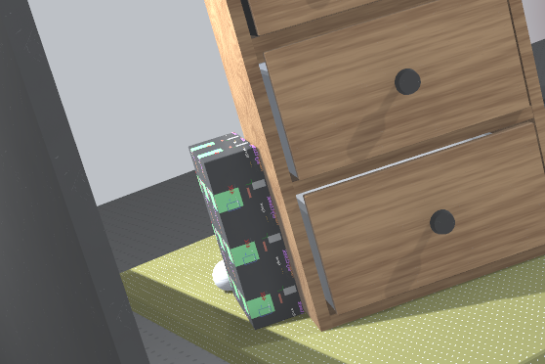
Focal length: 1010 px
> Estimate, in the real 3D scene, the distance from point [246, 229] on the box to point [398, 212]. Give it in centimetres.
Roughly 17.9 centimeters
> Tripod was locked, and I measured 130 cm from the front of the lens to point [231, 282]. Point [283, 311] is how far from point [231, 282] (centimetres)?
Roughly 12.8 centimeters
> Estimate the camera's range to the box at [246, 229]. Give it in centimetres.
Roughly 116.8 centimeters
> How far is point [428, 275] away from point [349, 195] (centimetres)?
Roughly 13.2 centimeters
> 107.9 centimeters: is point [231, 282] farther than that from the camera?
Yes
